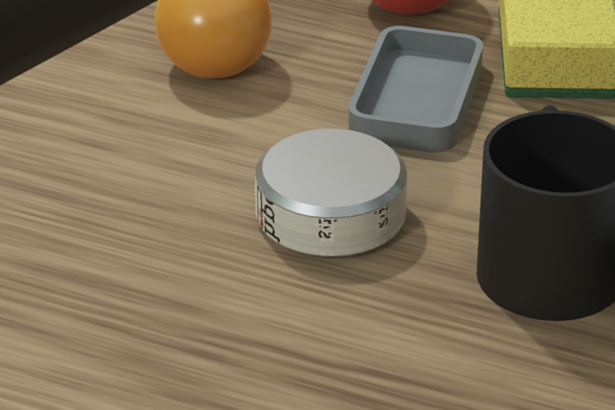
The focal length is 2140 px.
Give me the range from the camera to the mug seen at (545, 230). ~1.107 m
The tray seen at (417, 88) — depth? ~1.322 m
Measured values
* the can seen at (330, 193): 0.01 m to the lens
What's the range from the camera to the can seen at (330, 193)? Roughly 1.176 m. The 0.01 m figure must have the wrong number or unit.
